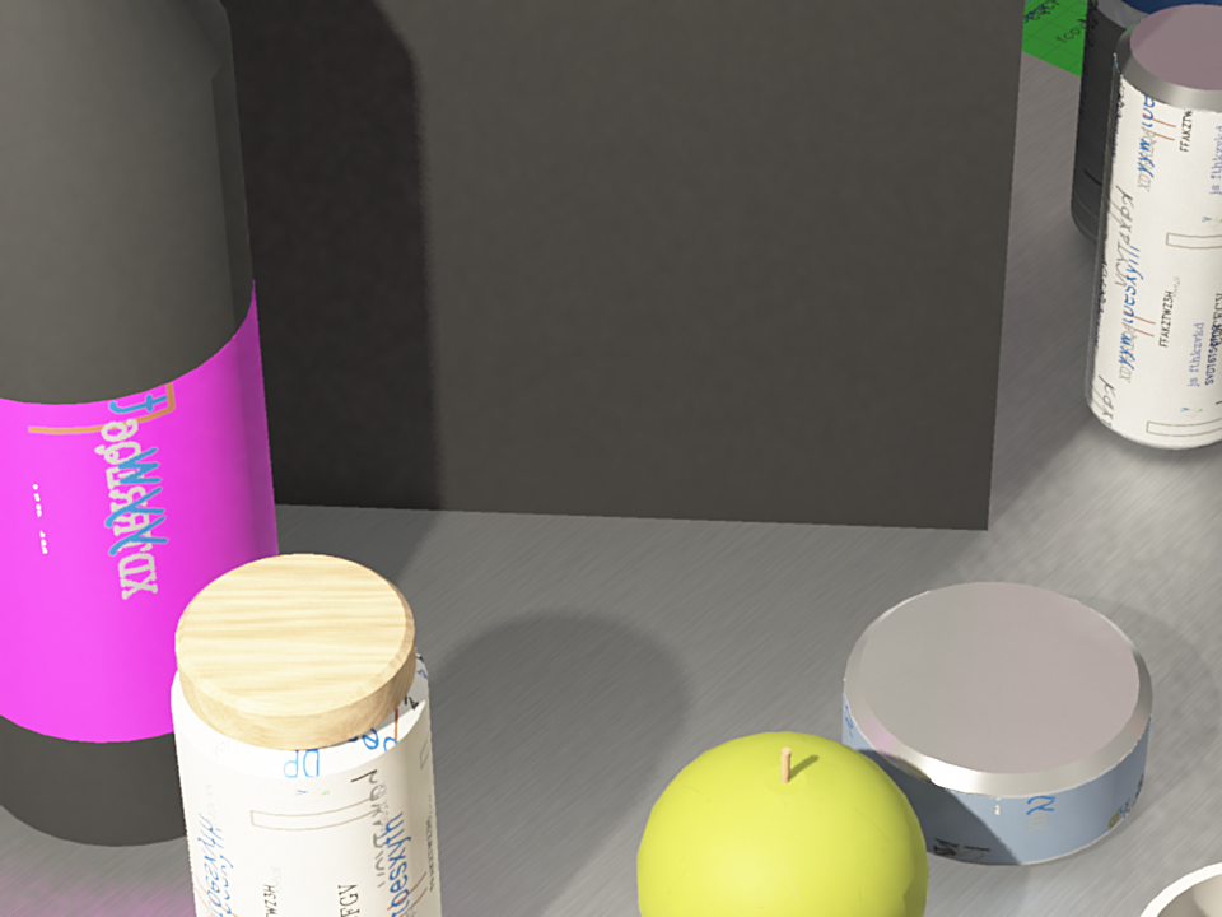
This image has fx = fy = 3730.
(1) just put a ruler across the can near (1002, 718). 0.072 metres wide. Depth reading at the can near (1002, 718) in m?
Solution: 0.874 m.
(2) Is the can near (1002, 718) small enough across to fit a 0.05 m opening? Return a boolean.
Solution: False
